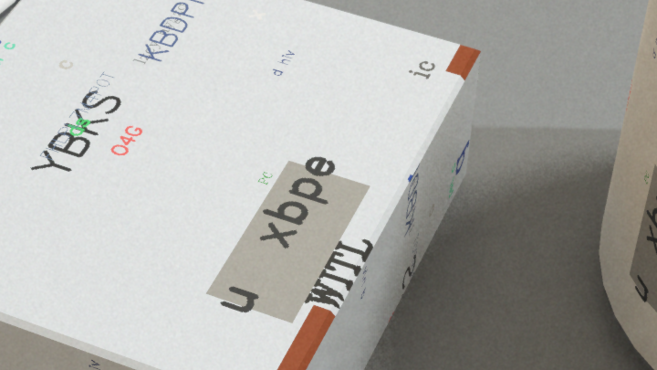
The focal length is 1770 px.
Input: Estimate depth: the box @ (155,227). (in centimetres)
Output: 24 centimetres
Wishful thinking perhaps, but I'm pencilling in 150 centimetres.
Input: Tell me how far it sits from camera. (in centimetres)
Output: 24 centimetres
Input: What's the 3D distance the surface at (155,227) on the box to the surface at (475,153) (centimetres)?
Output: 7 centimetres
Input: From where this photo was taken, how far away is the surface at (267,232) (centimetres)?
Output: 24 centimetres
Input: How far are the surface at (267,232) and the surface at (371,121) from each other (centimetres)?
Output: 3 centimetres
